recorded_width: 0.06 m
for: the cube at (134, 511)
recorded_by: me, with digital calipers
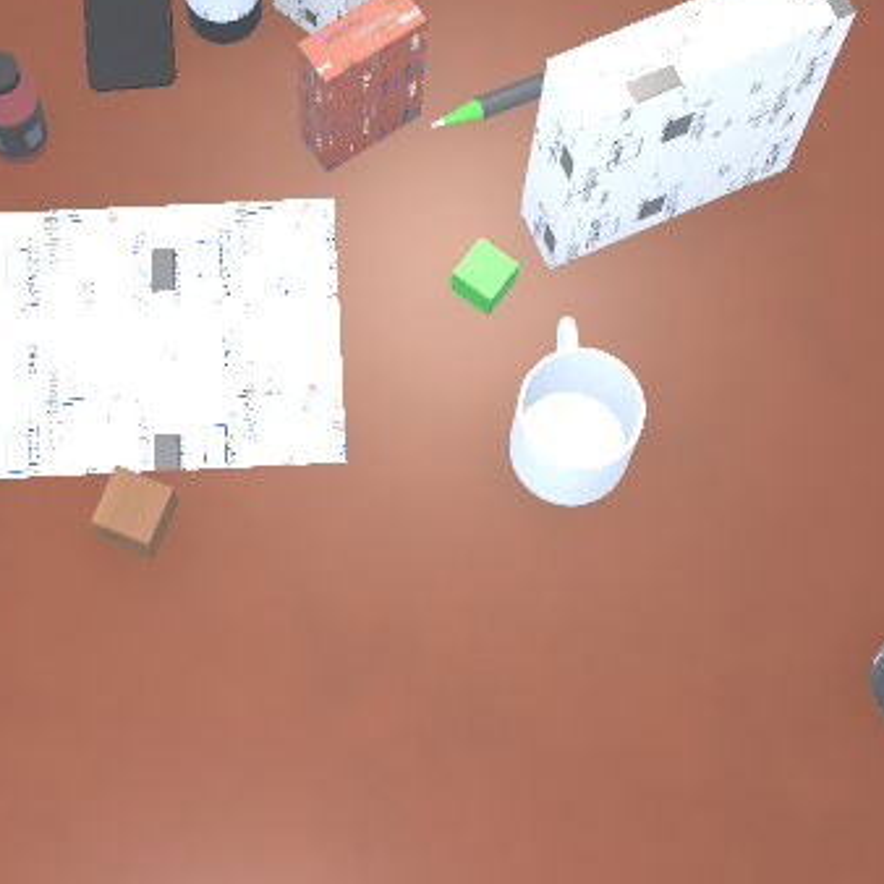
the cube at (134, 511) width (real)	0.06 m
